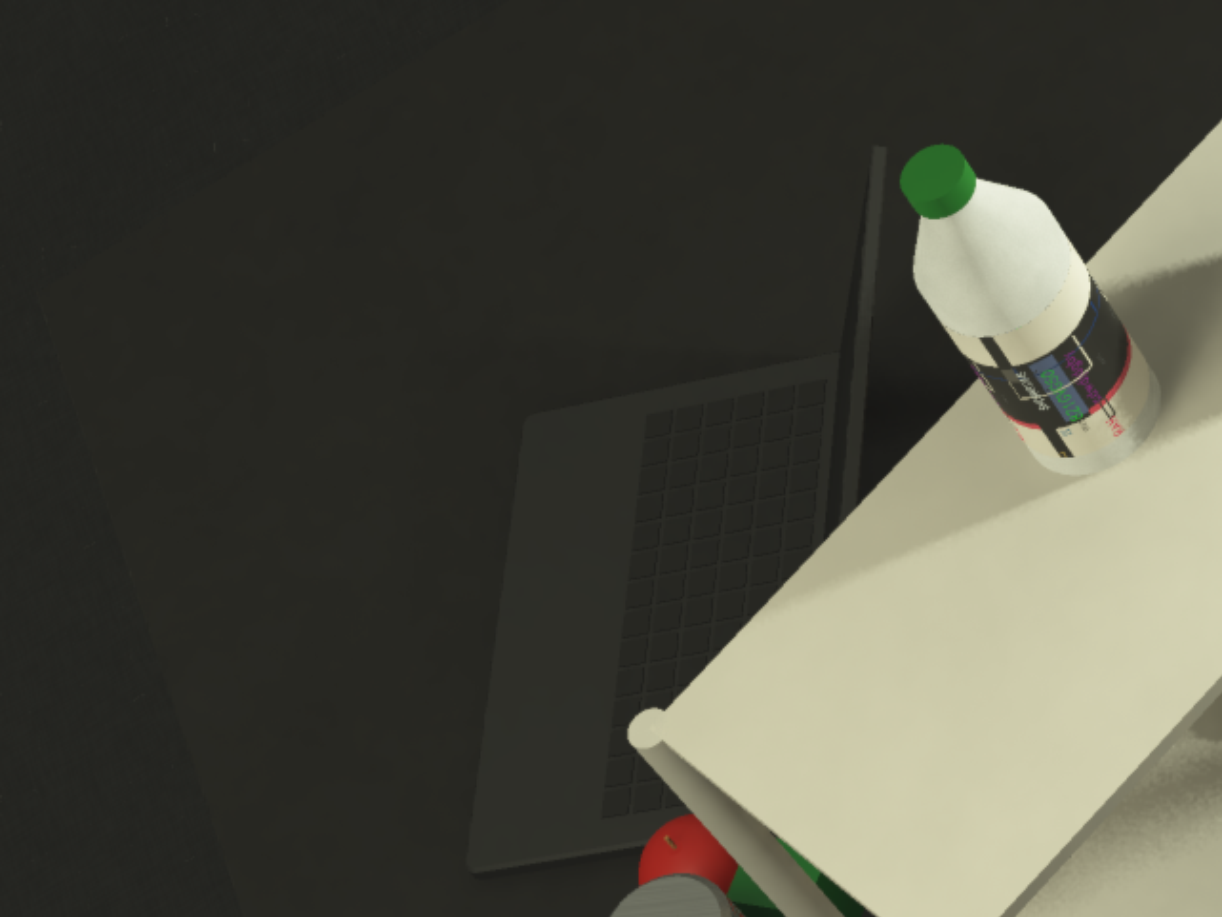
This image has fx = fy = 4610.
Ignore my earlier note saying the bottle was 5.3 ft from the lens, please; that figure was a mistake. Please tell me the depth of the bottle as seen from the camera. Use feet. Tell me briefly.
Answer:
That's 6.6 ft.
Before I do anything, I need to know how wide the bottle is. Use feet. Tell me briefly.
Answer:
Just about 0.2 ft.
